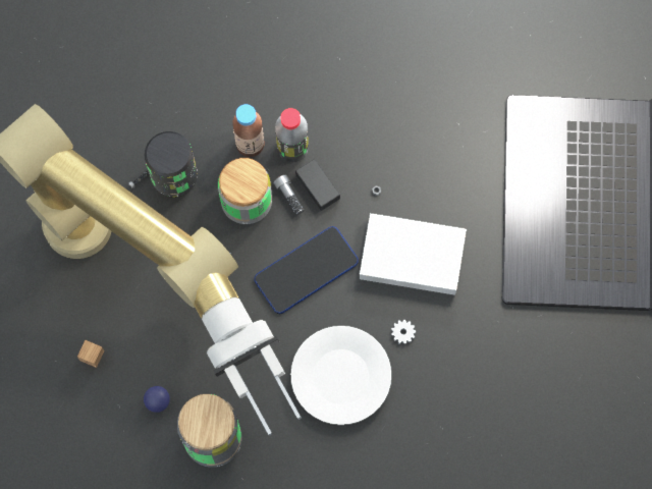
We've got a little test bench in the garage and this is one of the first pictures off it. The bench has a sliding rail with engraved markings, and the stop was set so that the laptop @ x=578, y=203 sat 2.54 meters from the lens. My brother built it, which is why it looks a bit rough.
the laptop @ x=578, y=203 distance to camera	2.54 meters
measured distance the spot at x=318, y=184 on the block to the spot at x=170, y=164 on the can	0.22 meters
